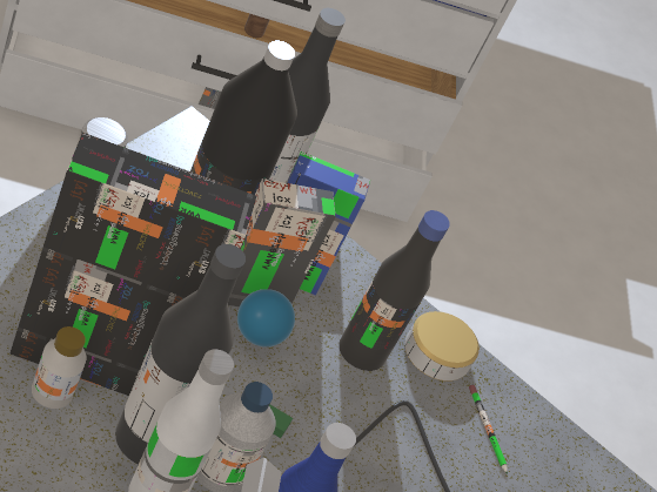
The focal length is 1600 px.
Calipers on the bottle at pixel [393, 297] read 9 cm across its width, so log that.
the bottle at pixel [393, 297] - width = 9 cm
